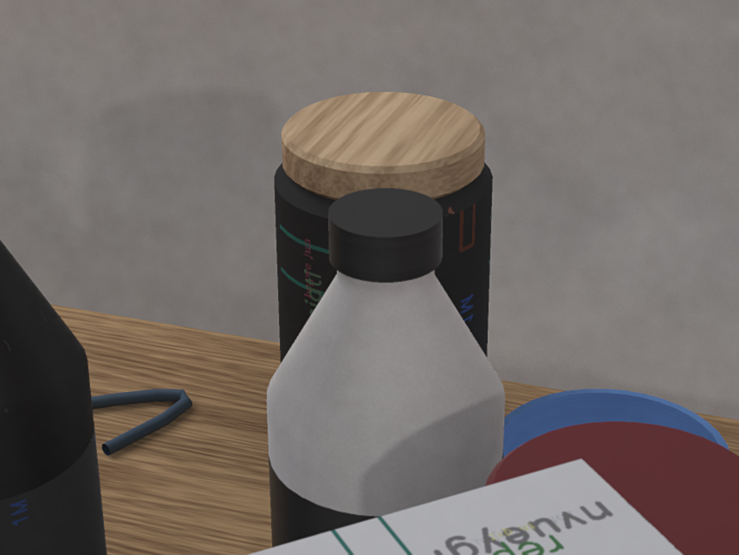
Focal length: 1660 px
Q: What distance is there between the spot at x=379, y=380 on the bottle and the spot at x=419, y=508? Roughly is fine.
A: About 7 inches
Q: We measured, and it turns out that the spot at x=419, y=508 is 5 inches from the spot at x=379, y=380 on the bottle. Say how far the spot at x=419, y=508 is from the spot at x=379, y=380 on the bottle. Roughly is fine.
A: 5 inches
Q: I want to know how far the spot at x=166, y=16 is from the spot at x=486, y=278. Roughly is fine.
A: About 10 inches
